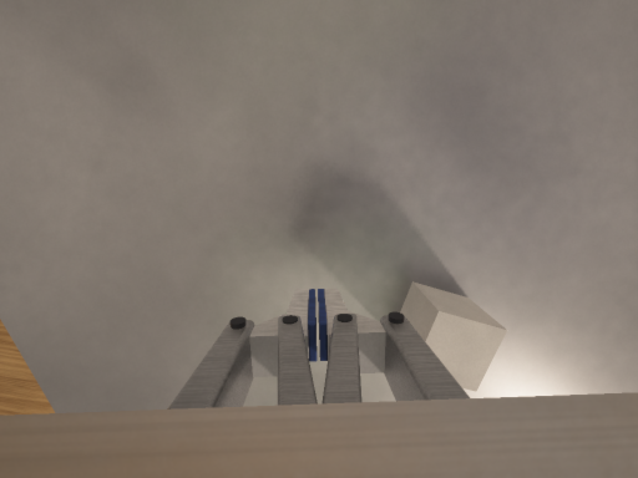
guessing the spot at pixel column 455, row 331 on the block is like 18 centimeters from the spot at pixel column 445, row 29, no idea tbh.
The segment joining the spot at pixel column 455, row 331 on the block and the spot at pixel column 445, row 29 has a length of 13.6 centimeters.
